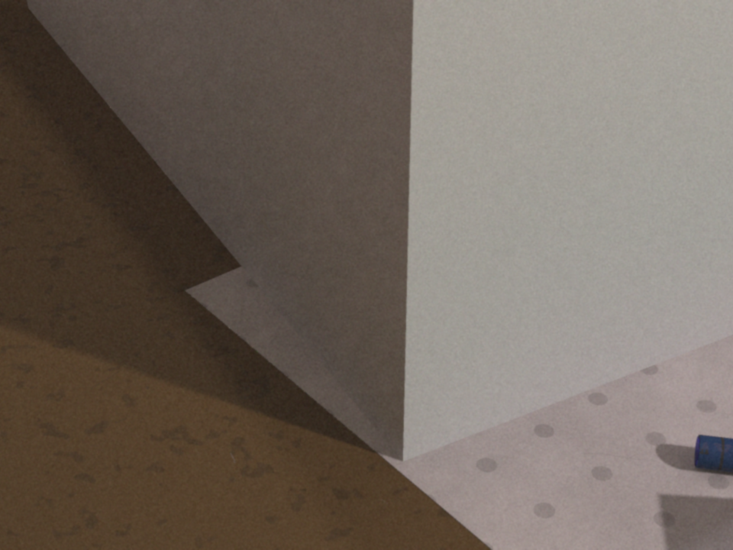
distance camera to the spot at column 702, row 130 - 15.7 inches
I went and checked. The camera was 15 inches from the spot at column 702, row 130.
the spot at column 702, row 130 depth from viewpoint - 15 inches
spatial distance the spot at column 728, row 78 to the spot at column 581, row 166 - 2.1 inches
